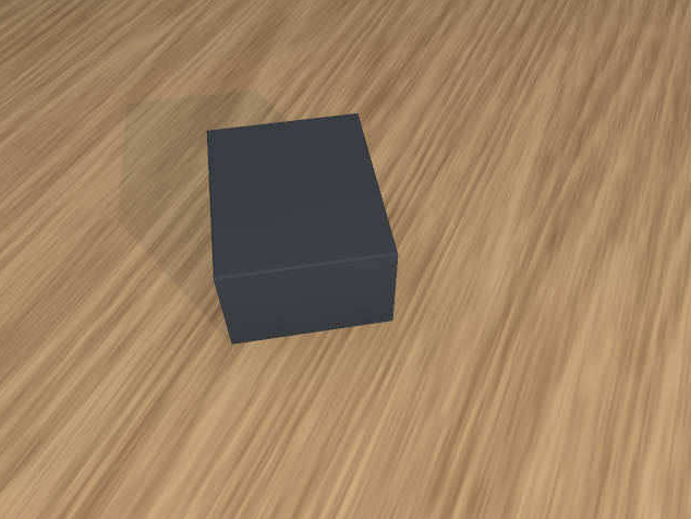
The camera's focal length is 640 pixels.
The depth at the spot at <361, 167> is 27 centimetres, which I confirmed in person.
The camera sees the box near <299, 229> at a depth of 24.8 centimetres.
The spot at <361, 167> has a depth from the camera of 27 centimetres.
